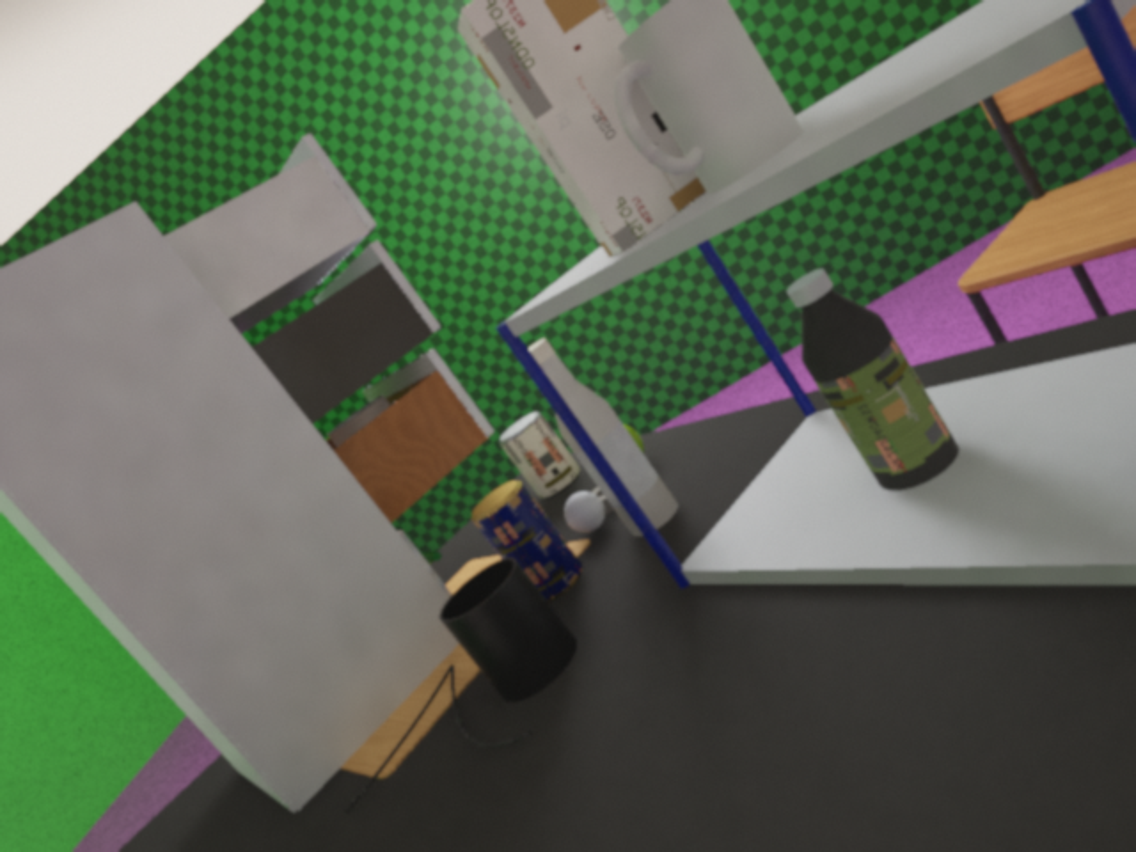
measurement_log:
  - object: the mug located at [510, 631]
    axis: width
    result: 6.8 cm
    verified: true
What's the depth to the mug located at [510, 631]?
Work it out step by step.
Real size = 6.8 cm, as given
Opposite edges: (472, 659), (547, 602)
Size in the image = √((547 − 472)² + (659 − 602)²) = 94 px
Focal length ≈ 850 px
Depth = focal length × real size ÷ size in the image = 850 × 6.8 ÷ 94 = 61.5 cm
